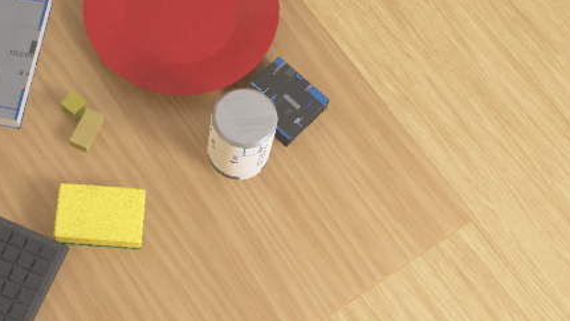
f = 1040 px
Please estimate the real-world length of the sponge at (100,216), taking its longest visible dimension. 0.1 m
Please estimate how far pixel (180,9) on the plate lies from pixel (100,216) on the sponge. 0.3 m
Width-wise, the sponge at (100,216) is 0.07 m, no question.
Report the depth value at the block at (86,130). 1.27 m
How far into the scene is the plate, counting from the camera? 1.35 m
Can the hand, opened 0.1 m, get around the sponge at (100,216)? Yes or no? yes
